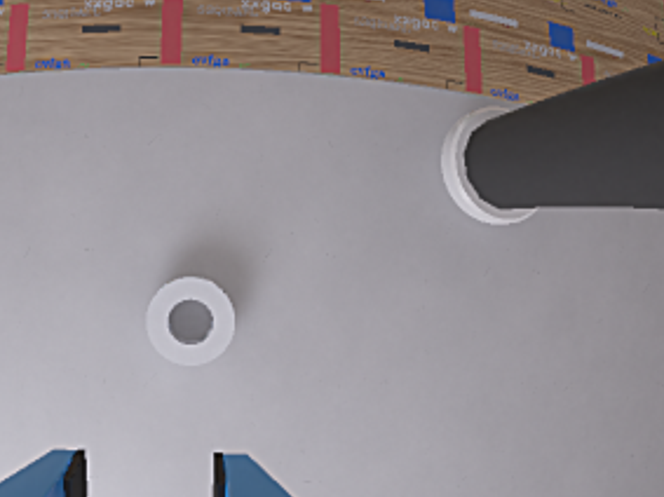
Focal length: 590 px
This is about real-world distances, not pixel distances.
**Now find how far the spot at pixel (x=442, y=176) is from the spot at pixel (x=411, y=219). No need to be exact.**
~4 centimeters

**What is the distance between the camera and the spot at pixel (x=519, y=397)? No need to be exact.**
~47 centimeters

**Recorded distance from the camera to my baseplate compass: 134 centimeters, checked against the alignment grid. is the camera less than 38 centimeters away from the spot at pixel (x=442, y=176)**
nope

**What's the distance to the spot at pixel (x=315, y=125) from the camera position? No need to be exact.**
~43 centimeters

